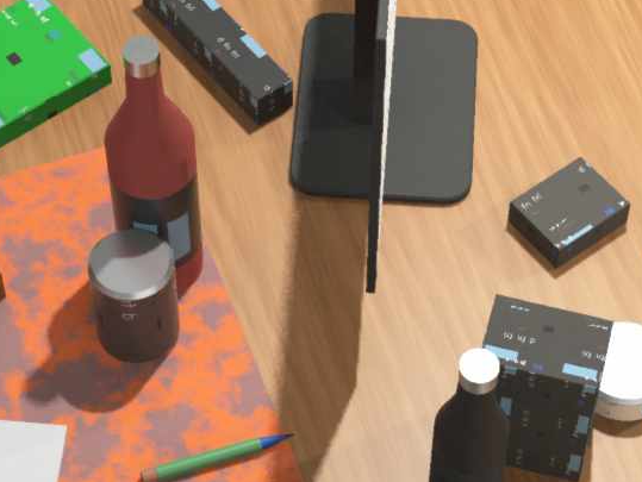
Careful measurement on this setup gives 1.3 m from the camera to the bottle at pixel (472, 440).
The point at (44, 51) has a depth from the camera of 1.6 m.
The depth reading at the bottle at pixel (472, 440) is 1.3 m.
